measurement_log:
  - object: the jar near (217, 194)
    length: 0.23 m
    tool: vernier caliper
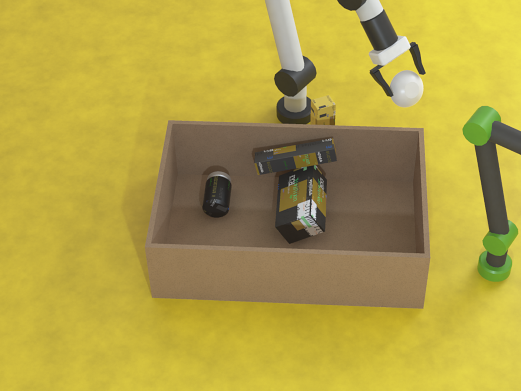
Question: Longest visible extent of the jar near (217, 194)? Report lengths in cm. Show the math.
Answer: Physical size = 23.0 cm (given)
There's nothing to calculate: the length is 23.0 cm.
